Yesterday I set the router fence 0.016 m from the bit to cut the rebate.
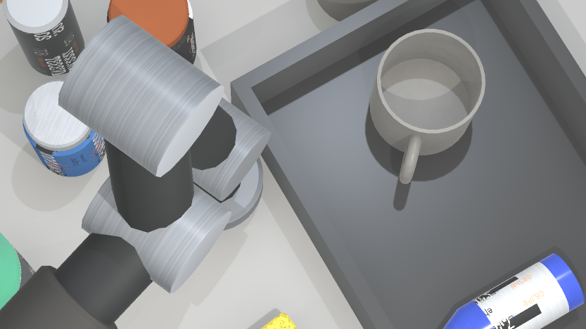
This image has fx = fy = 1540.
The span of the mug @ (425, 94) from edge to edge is 0.11 m.
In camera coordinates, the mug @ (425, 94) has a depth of 1.36 m.
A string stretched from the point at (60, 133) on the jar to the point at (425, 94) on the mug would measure 0.33 m.
